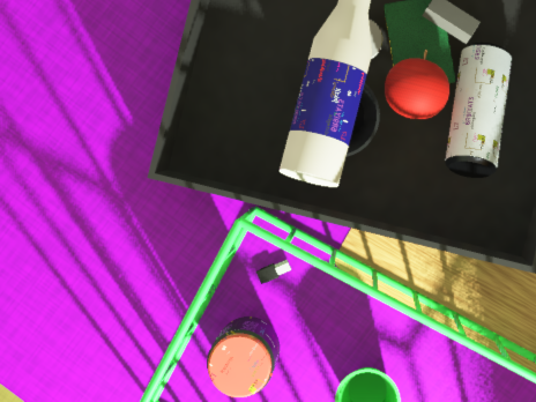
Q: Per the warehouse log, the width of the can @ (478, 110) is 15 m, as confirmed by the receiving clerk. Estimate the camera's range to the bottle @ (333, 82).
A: ~1.7 m.
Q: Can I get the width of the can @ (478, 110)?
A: I think there's been a mix-up: it looks like 0.05 m, not 15 m.
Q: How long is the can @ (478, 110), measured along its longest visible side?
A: ~0.14 m.
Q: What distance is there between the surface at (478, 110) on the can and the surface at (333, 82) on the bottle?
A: ~0.17 m.
